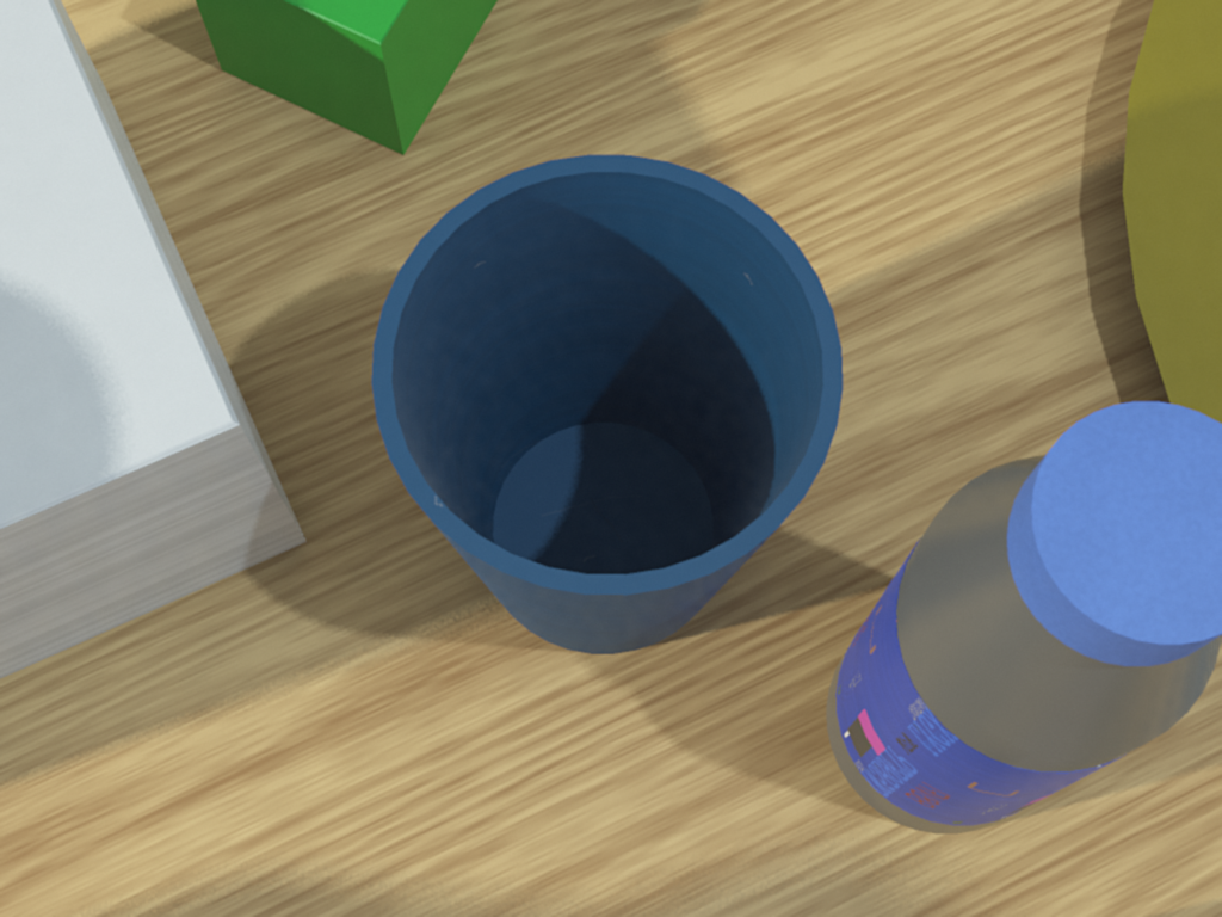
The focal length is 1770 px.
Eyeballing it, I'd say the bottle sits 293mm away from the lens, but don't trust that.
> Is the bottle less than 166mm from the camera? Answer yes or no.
No.
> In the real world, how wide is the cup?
Approximately 70mm.
